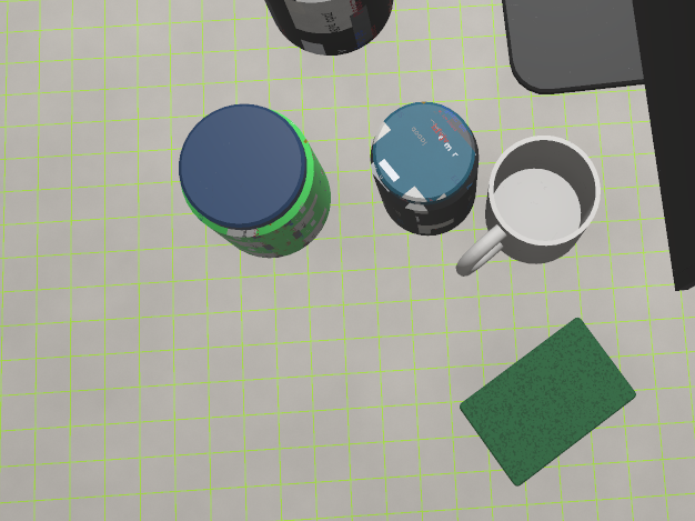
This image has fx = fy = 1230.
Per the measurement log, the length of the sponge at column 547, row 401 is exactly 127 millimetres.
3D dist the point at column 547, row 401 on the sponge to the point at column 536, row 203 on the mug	182 millimetres.
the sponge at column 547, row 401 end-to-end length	127 millimetres.
